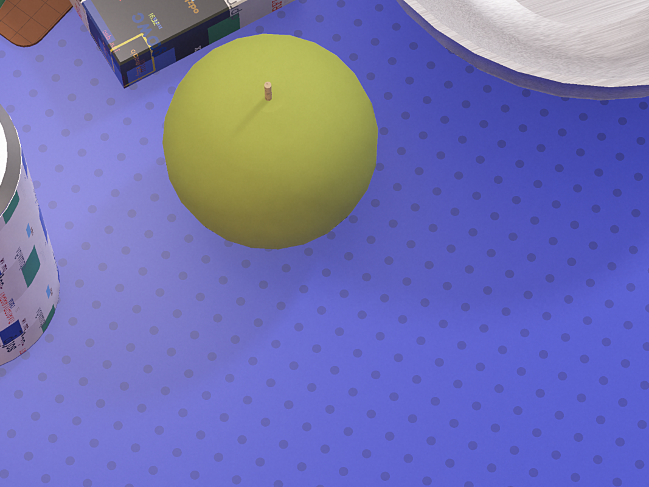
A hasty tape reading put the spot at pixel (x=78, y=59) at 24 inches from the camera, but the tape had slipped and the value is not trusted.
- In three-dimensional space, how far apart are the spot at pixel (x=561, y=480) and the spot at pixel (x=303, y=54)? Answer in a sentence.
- I get 7.1 inches.
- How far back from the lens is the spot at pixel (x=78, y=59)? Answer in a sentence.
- It's about 33.7 inches away.
